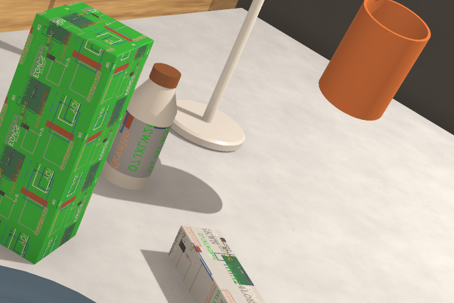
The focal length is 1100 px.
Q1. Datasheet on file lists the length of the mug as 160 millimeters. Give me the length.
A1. 160 millimeters.

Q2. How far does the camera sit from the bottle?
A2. 1397 millimeters.

